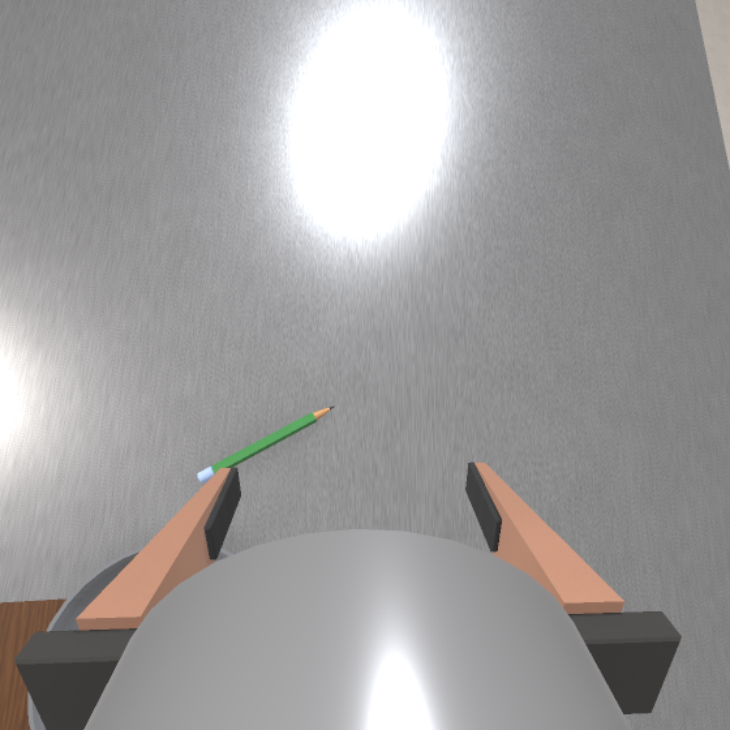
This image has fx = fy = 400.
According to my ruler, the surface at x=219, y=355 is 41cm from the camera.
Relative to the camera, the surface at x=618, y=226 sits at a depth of 54.4cm.
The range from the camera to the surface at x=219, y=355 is 41cm.
